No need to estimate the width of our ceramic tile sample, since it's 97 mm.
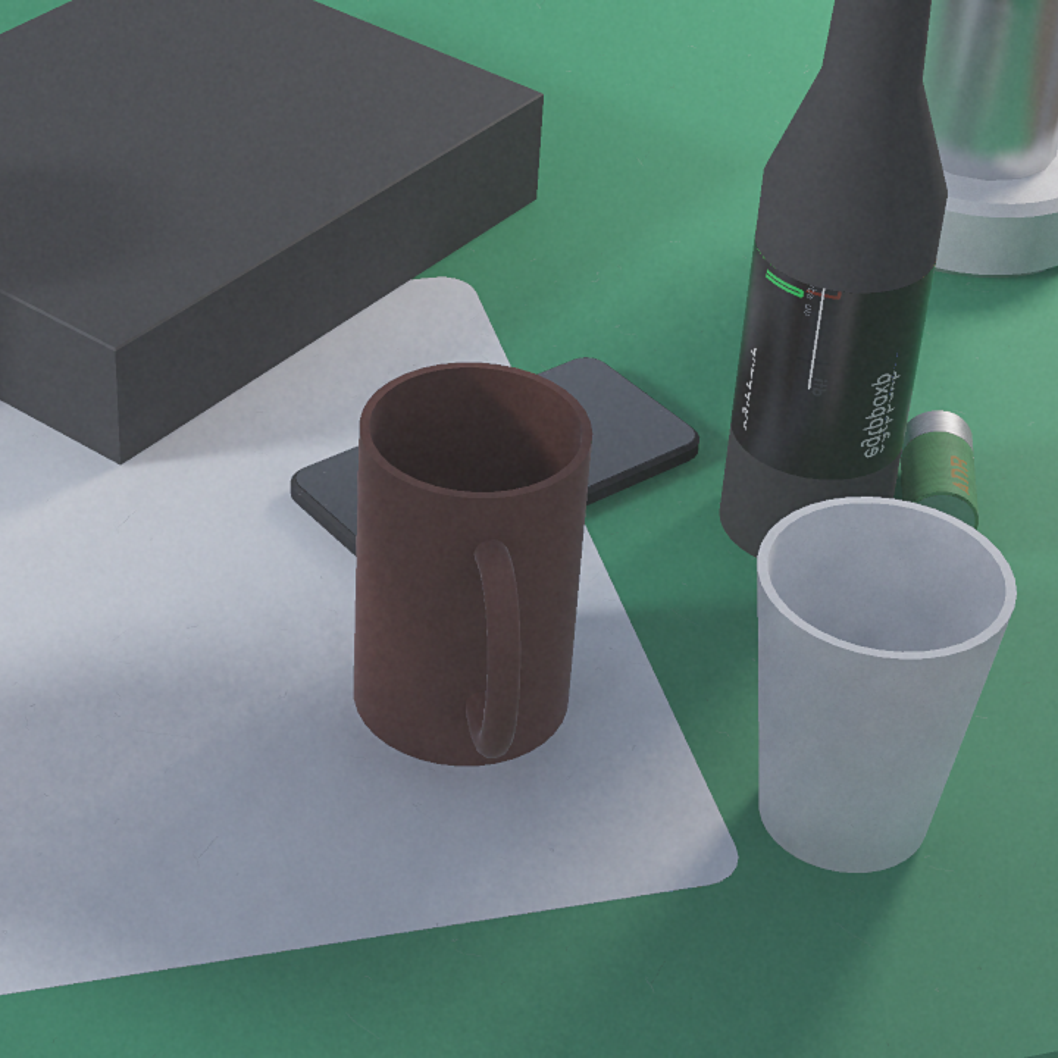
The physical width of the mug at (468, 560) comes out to 68 mm.
